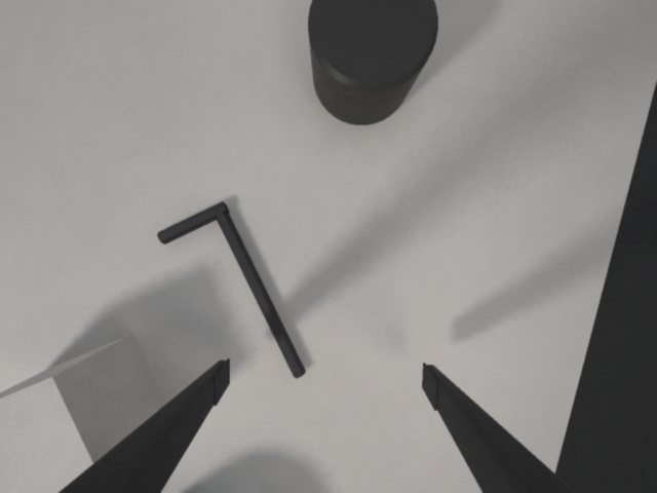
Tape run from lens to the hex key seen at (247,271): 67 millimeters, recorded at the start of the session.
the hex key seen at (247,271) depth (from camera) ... 67 millimeters
